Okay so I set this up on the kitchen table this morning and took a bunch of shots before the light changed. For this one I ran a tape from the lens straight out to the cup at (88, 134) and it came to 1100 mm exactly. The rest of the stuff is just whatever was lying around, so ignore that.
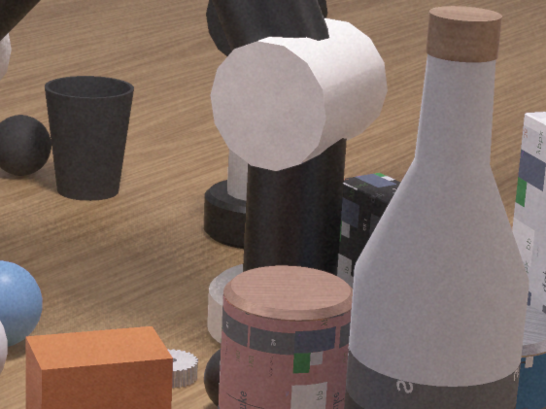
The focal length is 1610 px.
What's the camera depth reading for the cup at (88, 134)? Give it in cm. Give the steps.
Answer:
Distance from the camera = 110.0 cm (as stated)
Answer: 110.0 cm
